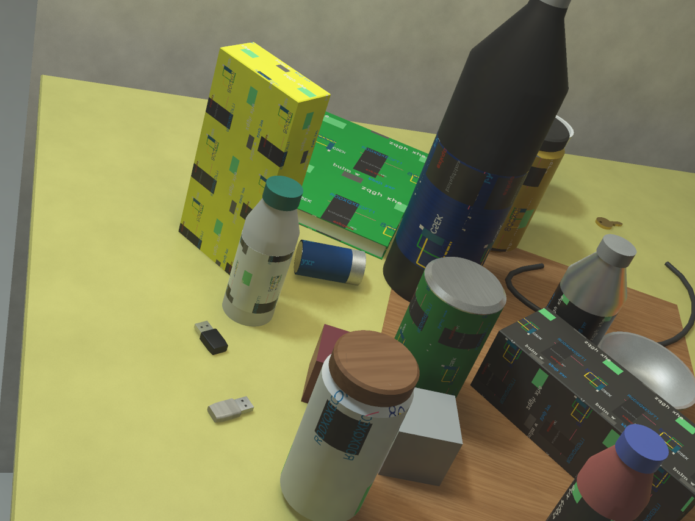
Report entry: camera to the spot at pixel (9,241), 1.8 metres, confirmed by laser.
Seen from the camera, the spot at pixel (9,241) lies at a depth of 1.8 metres.
